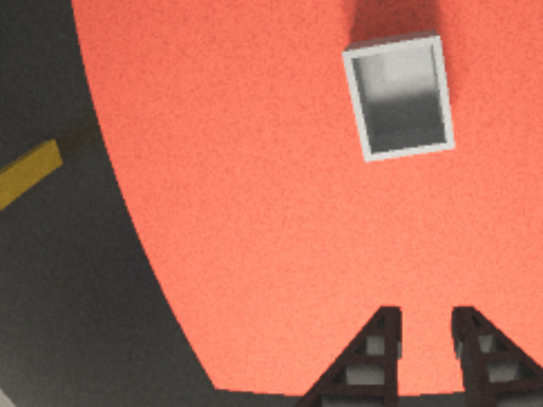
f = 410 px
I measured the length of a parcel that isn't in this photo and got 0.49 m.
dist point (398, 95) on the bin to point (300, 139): 0.116 m.
